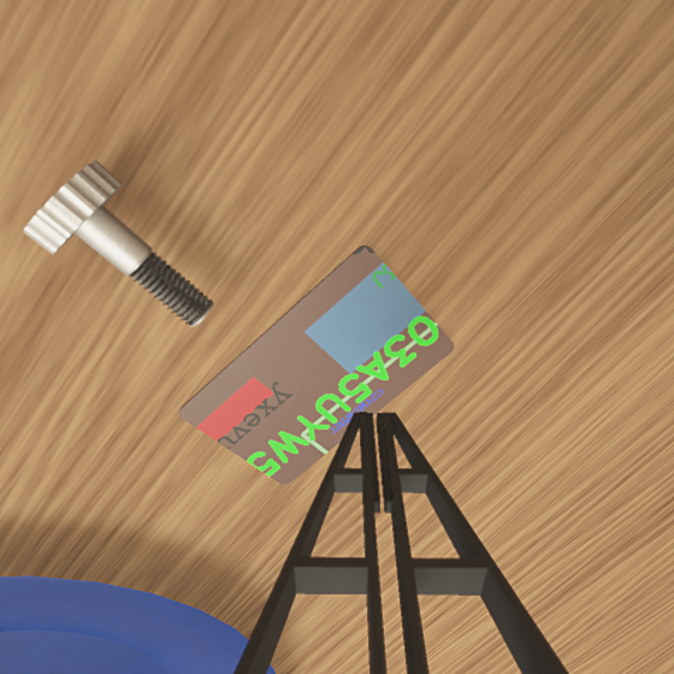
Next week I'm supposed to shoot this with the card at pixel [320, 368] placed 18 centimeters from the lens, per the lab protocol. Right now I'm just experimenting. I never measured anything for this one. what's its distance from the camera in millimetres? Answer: 161
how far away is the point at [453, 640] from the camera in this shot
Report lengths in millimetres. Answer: 263
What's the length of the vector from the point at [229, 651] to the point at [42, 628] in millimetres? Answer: 76
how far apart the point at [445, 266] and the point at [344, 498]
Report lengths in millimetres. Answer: 105
